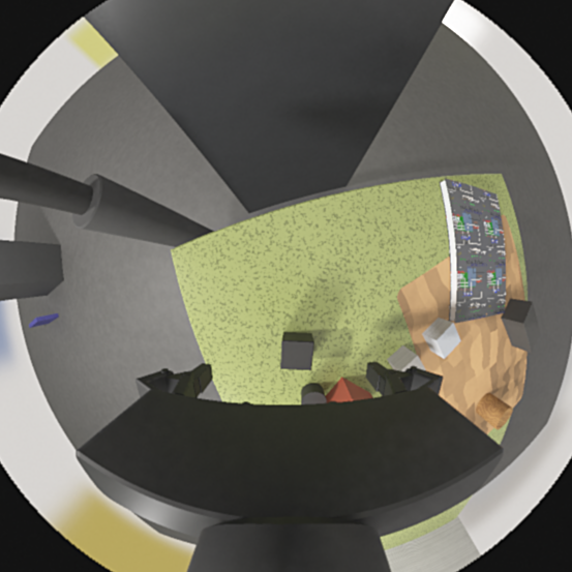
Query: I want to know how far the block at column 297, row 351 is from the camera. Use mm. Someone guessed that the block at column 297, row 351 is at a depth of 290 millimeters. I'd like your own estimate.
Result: ~181 millimeters
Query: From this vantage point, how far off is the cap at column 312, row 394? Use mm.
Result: ~192 millimeters
